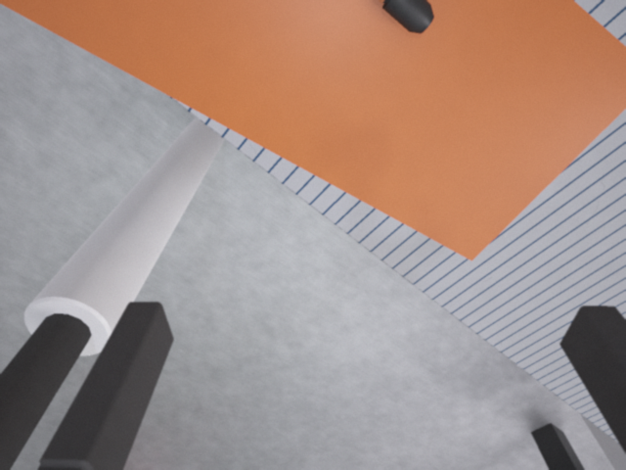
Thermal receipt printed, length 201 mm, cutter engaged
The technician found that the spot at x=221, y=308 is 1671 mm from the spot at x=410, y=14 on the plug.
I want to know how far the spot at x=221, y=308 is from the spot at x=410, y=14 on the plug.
1671 mm, going by the figure you gave.
